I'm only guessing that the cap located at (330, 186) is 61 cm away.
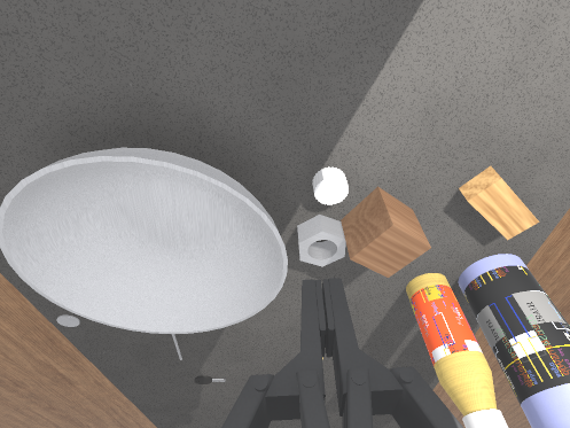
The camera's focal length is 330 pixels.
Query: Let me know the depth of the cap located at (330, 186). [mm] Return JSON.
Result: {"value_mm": 237}
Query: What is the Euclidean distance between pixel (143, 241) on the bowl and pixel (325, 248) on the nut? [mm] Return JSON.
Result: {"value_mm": 153}
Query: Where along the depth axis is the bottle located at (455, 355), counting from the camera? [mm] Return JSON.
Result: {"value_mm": 271}
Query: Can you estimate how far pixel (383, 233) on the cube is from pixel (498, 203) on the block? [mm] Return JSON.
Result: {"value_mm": 103}
